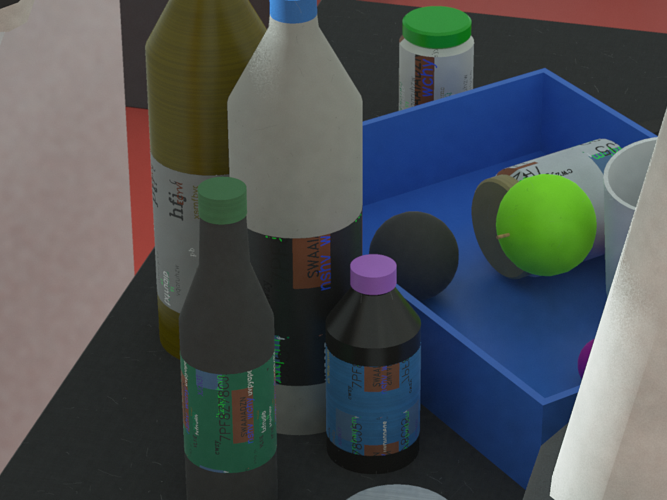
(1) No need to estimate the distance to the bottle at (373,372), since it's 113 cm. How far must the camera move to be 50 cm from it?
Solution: 63 cm
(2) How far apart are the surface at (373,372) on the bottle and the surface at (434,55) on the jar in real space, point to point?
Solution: 35 cm
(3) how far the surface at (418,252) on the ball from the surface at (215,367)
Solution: 21 cm
